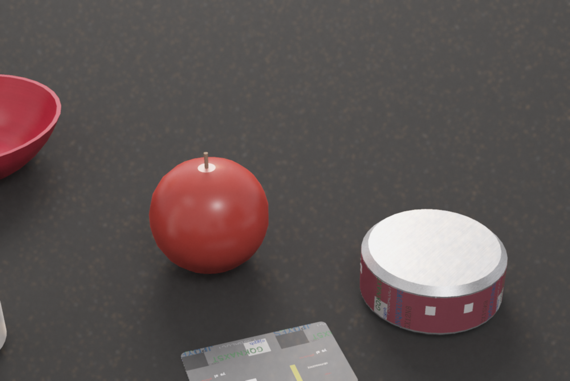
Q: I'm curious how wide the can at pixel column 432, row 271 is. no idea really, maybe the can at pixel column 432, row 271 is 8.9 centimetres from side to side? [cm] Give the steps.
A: Distance ≈ 55.0 cm
Edges: (360, 268), (505, 276)
Apparent size = sqrt((505 - 360)^2 + (276 - 268)^2) = 145 px
Focal length ≈ 960 px
Real size = distance * apparent size / focal length = 55.0 * 145 / 960 = 8.3 cm
